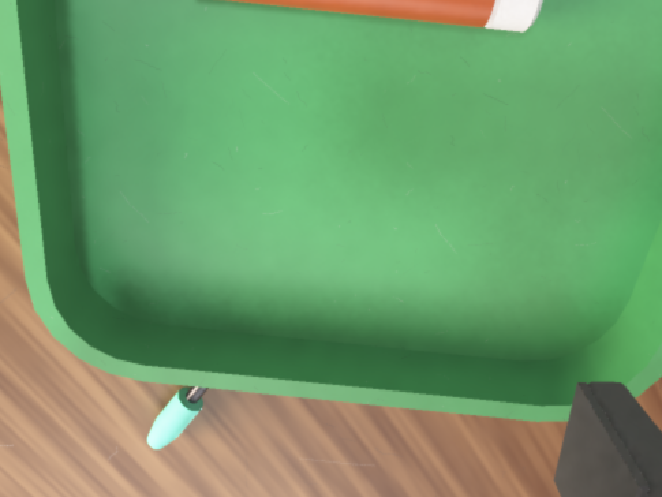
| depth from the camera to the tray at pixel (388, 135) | 13.9cm |
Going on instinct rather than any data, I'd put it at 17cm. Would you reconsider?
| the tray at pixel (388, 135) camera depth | 13.9cm |
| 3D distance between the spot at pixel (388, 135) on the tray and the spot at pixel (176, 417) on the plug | 9.9cm |
